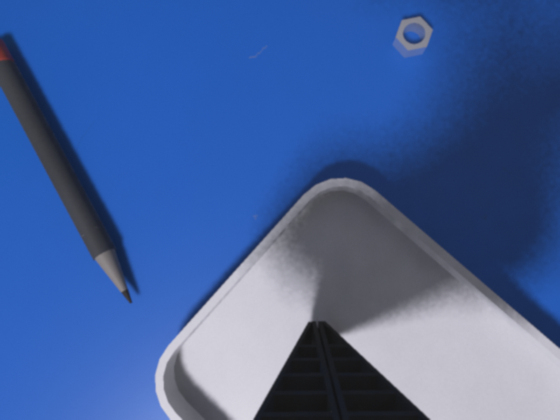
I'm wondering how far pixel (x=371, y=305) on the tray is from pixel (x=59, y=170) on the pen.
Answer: 13.6 centimeters.
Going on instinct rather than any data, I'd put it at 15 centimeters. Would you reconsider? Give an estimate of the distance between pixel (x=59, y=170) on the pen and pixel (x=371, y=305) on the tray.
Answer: 13.6 centimeters.
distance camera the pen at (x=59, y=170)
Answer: 17 centimeters.
